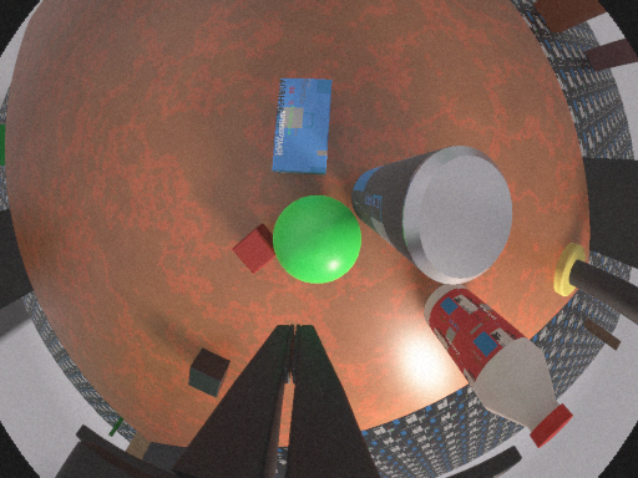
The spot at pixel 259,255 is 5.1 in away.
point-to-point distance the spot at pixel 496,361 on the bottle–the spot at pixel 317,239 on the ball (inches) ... 4.3
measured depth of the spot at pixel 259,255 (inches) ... 5.1
